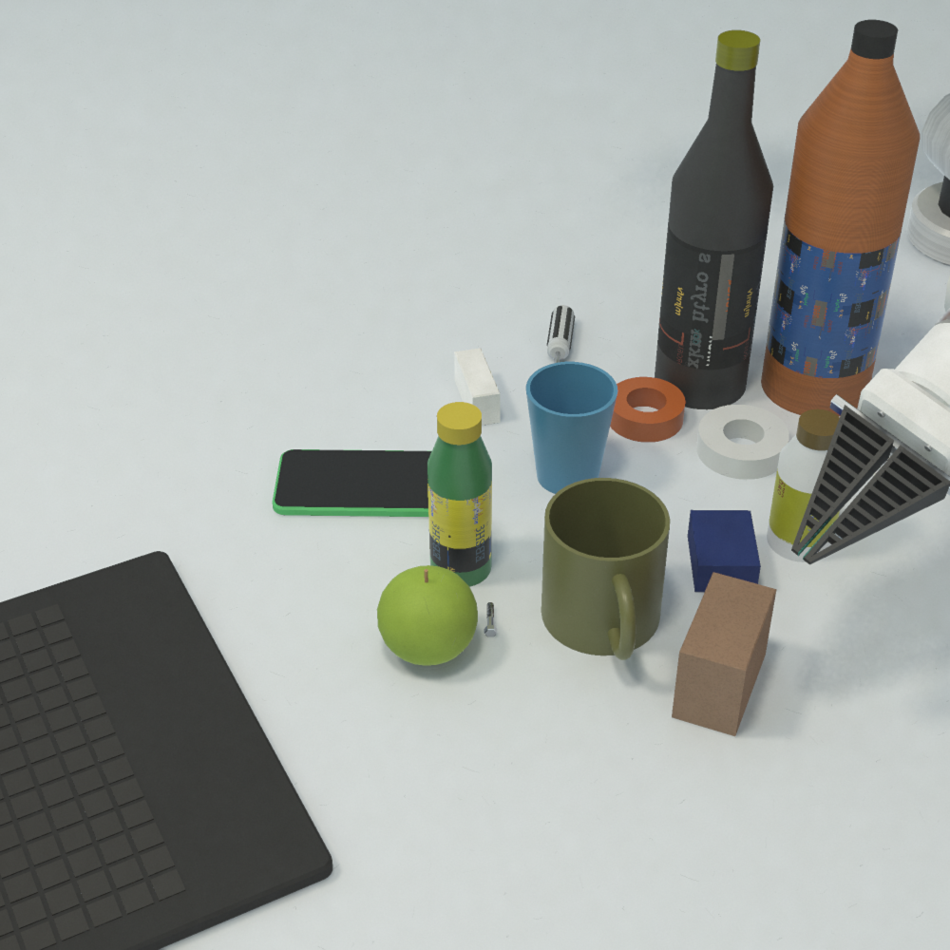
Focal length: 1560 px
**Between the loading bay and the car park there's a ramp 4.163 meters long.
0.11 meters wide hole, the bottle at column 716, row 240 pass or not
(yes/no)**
yes

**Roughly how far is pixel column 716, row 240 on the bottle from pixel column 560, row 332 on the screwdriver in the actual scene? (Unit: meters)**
It comes to 0.194 meters.

